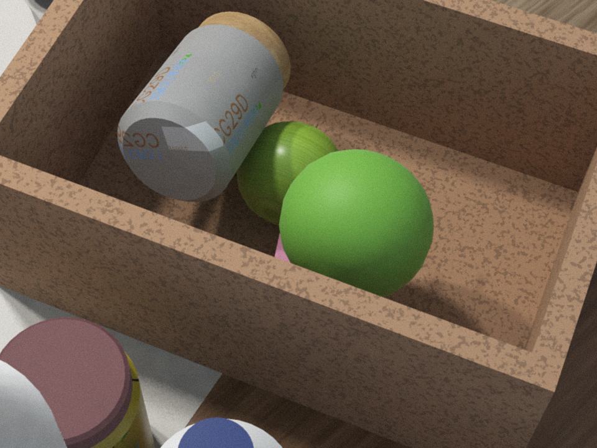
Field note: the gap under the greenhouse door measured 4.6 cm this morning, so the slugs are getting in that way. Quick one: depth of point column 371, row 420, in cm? Relative to the camera, point column 371, row 420 sits at a depth of 59.9 centimeters.
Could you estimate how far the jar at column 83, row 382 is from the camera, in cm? Relative to the camera, the jar at column 83, row 382 sits at a depth of 51.1 centimeters.
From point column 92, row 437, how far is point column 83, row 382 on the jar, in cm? Between point column 83, row 382 on the jar and point column 92, row 437, the distance is 2.5 centimeters.
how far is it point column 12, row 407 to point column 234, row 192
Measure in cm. The segment joining point column 12, row 407 and point column 234, row 192 has a length of 34.7 centimeters.
